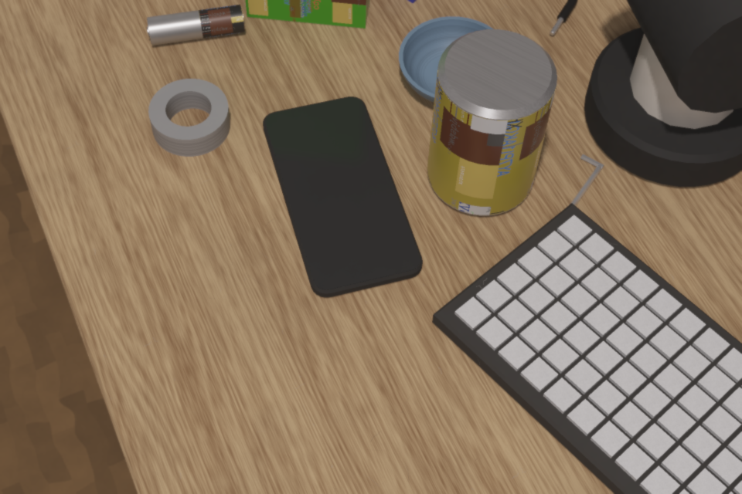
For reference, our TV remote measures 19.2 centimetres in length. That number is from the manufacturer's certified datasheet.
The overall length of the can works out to 12.5 centimetres.
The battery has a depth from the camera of 84.5 centimetres.
